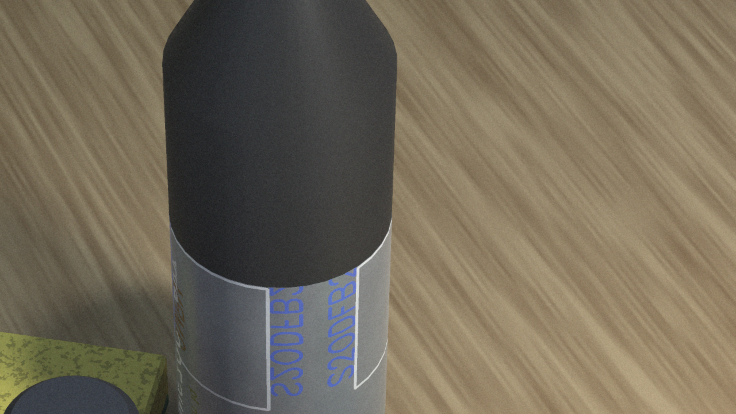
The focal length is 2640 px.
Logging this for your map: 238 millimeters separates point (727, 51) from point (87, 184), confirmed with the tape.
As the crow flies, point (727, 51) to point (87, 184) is 238 millimeters.
